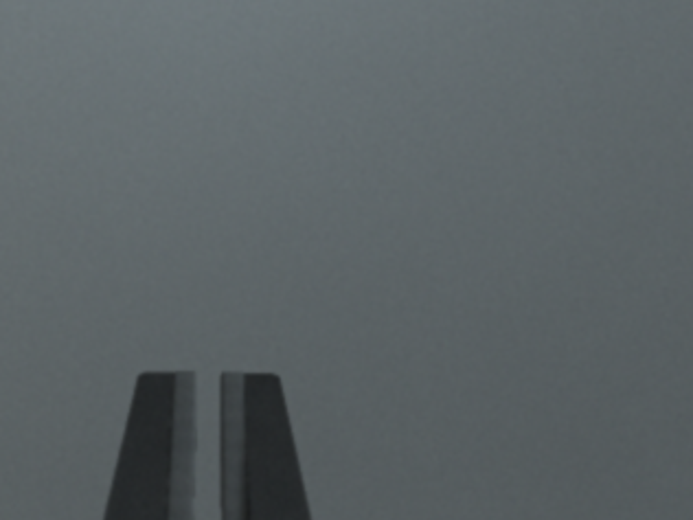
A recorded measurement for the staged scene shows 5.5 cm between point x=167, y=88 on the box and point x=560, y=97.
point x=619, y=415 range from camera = 17.8 cm
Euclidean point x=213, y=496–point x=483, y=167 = 7.7 cm
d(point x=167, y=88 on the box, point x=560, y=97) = 5.5 cm
